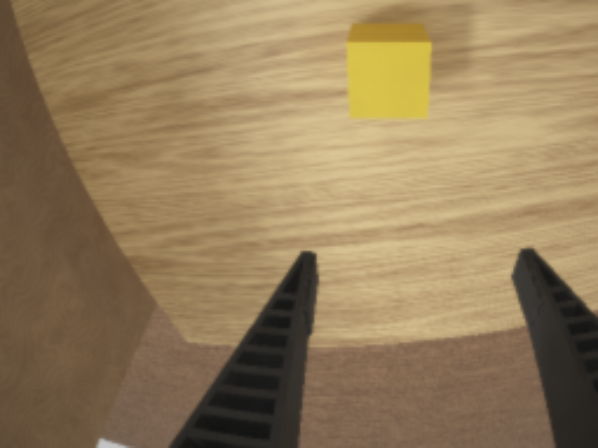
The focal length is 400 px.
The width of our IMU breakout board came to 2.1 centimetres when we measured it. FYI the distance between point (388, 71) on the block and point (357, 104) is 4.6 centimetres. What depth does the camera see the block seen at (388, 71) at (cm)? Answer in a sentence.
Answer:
The depth at the block seen at (388, 71) is 35.3 centimeters.
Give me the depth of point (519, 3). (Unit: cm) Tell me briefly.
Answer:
Point (519, 3) is at a depth of 34.4 centimeters.
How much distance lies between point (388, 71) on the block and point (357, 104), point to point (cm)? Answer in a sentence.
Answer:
In the real scene, point (388, 71) on the block and point (357, 104) are separated by 4.6 centimeters, point to point.
